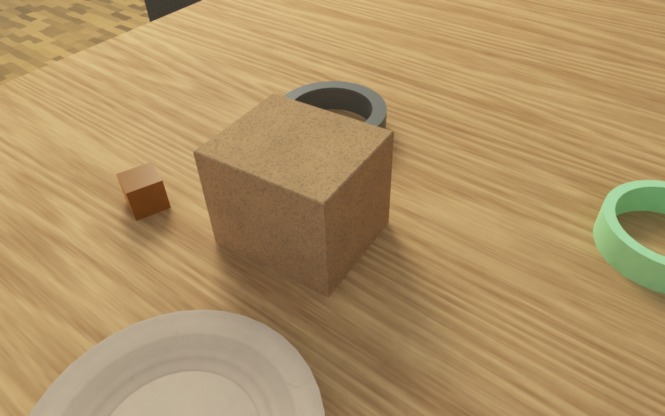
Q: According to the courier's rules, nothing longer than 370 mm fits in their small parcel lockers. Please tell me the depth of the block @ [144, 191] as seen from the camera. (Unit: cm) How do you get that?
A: Actual span ≈ 2.9 cm
Edge pixels: (125, 197), (163, 183)
Span in the image = √((163 - 125)² + (197 - 183)²) = 40 px
Focal length ≈ 530 px
Distance = focal length · actual span / span in the image = 530 · 2.9 / 40 = 38.4 cm
